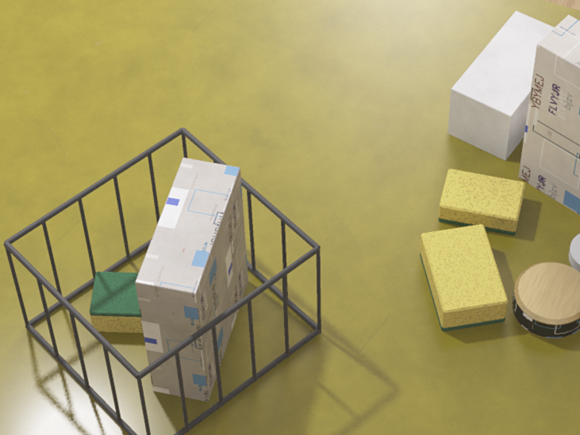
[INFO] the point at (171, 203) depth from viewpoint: 164 centimetres.
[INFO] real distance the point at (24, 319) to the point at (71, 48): 43 centimetres.
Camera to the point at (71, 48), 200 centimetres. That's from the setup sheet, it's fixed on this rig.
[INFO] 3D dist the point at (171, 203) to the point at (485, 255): 36 centimetres.
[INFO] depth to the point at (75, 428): 166 centimetres.
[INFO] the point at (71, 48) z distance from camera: 200 centimetres.
